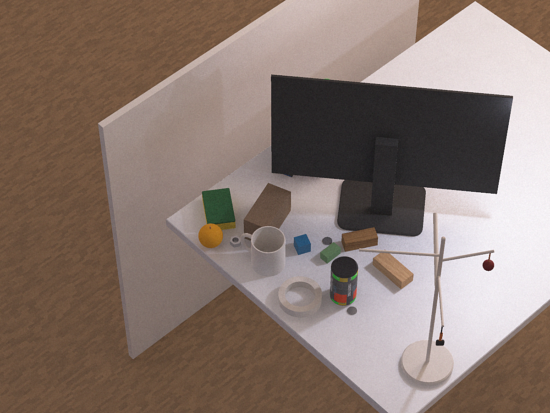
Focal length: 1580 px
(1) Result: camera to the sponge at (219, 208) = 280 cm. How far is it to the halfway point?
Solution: 140 cm
